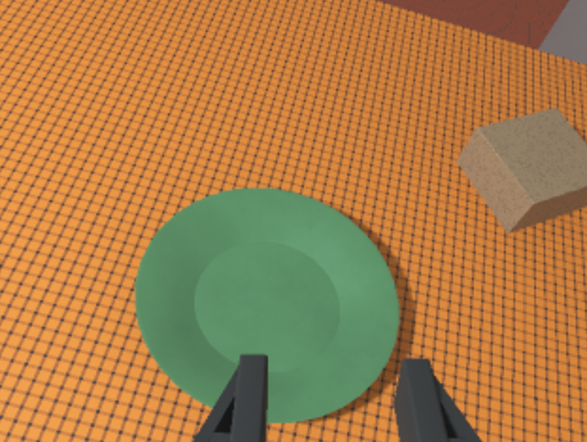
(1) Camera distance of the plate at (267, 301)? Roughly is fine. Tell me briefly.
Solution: Seen from the camera, the plate at (267, 301) lies at a depth of 47 cm.
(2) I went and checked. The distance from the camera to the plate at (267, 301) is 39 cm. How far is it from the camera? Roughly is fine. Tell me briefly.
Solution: Relative to the camera, the plate at (267, 301) sits at a depth of 39 cm.
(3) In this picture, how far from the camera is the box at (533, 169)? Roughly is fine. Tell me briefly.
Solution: Measured from the camera, the box at (533, 169) is 46 cm away.
